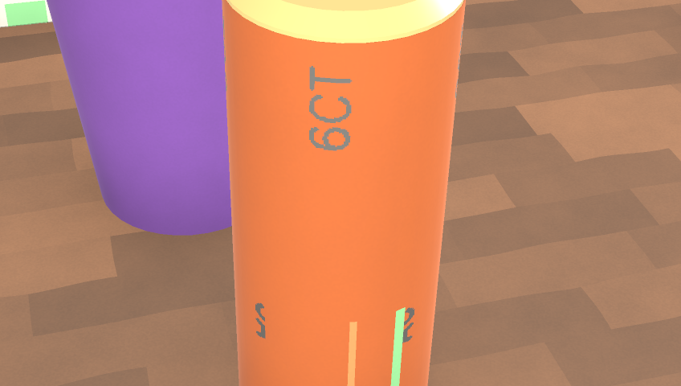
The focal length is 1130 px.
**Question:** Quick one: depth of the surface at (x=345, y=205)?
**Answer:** About 0.247 meters

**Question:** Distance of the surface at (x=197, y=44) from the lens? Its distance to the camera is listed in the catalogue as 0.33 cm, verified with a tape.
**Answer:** 0.33 cm can't be right. It looks like about 0.326 meters.

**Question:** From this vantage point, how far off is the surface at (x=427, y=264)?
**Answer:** About 0.273 meters

